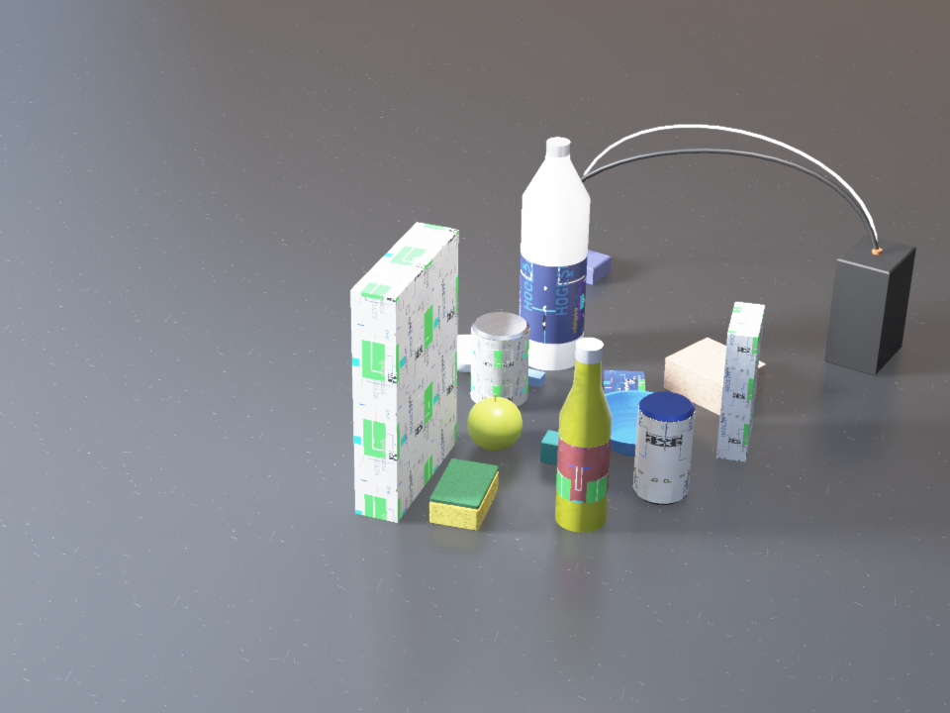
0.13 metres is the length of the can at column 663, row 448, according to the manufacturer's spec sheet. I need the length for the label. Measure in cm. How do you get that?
Real span = 13.0 cm (given)
Answer: 13.0 cm
